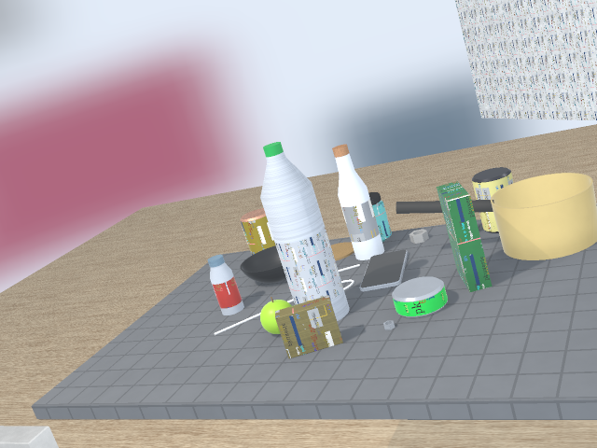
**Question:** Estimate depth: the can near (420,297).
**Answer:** 112.1 cm

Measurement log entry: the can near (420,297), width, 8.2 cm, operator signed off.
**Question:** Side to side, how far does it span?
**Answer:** 8.2 cm

